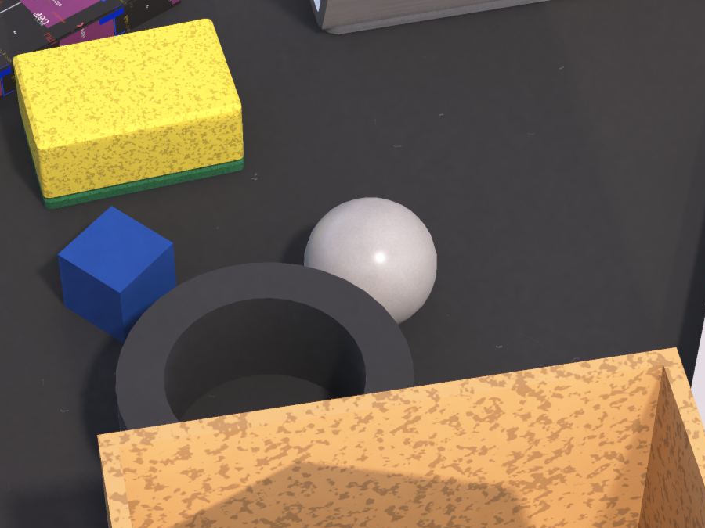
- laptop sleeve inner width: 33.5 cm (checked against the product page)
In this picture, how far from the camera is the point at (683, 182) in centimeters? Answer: 110
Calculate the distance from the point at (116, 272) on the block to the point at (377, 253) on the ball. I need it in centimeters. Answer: 10.4
